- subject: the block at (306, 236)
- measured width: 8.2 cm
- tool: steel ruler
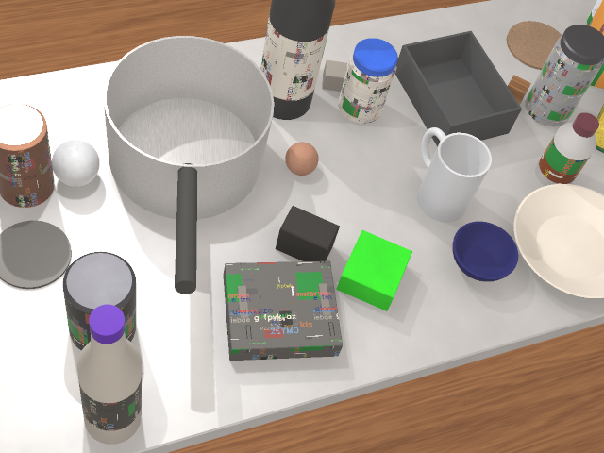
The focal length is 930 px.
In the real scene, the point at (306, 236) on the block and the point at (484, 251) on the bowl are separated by 30.6 cm, point to point.
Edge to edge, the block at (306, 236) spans 8.2 cm.
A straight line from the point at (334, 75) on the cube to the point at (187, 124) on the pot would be 27 cm long.
